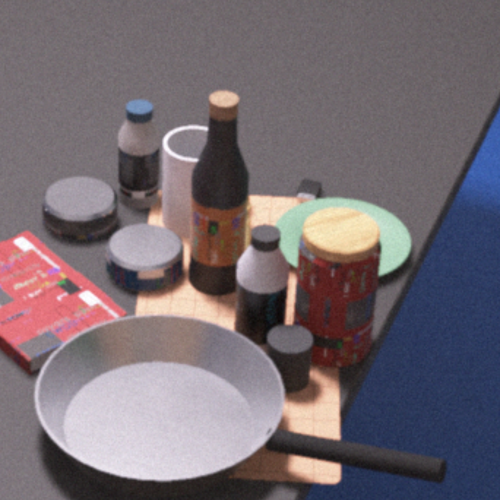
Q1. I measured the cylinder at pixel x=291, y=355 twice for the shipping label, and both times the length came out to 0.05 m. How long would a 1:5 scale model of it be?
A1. Going by the figure you gave, it's 0.01 m.

